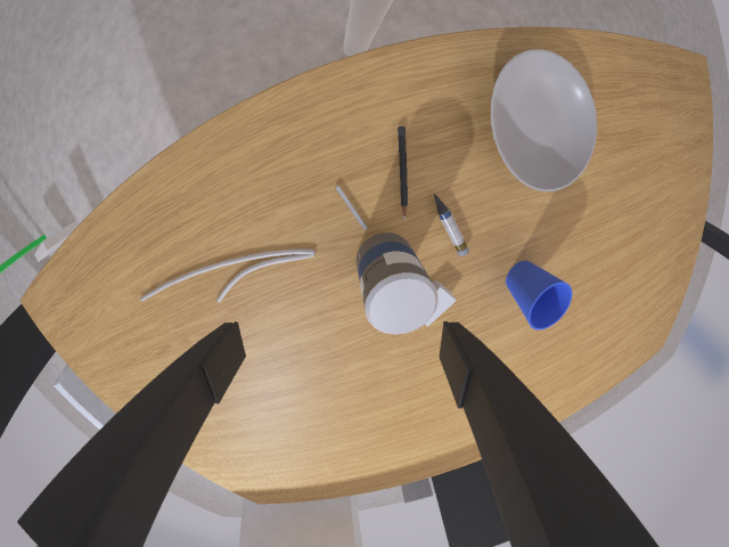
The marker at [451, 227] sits 34.1 centimeters from the camera.
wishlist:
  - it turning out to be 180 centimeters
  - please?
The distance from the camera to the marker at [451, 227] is 34.1 centimeters.
